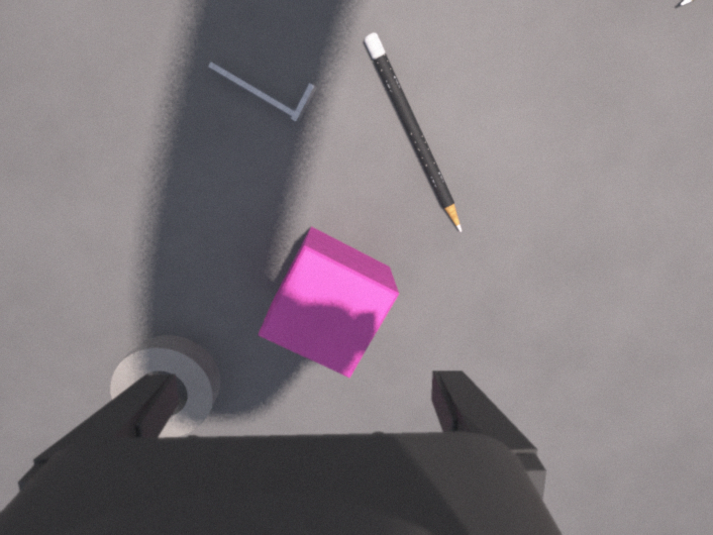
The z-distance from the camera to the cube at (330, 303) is 0.242 metres.
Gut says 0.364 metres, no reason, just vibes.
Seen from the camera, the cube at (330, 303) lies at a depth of 0.242 metres.
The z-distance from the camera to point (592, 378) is 0.319 metres.
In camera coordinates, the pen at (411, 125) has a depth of 0.265 metres.
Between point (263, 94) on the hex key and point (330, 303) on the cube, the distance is 0.122 metres.
